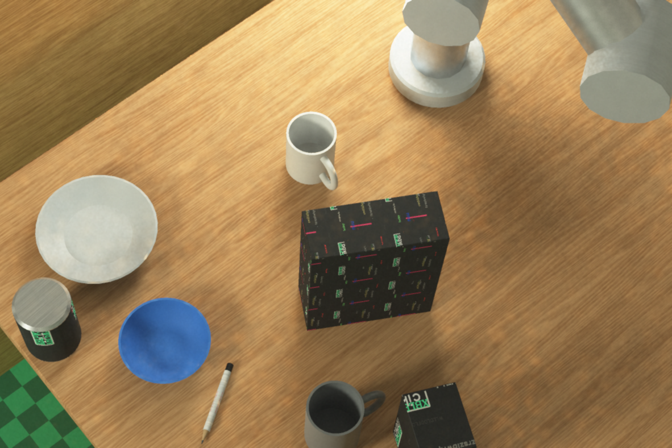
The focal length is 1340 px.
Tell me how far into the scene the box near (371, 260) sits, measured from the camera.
The depth is 1.61 metres.
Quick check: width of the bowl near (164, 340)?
0.12 metres wide.
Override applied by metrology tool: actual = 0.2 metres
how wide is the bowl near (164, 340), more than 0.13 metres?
yes
